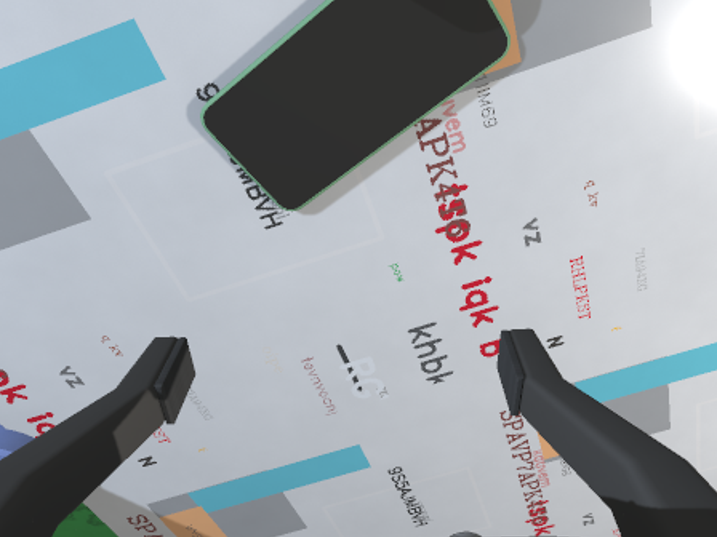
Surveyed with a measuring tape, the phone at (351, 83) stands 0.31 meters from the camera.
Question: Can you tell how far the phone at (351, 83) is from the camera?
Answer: 0.31 meters

